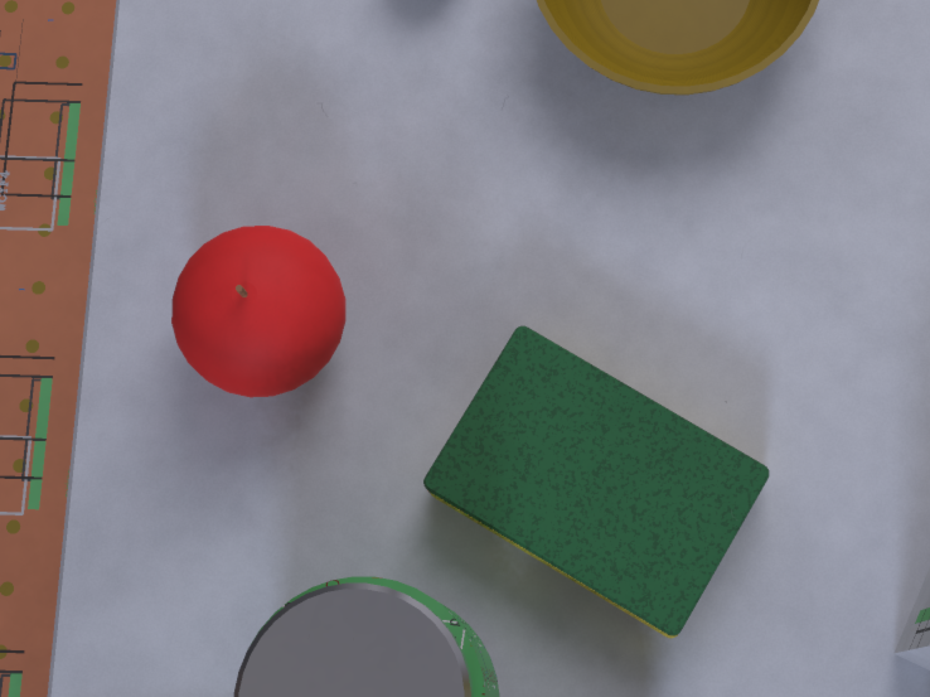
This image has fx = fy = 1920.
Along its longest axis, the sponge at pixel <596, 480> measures 4.3 inches.
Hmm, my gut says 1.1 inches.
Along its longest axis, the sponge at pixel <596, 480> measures 4.3 inches.
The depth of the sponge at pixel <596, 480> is 28 inches.
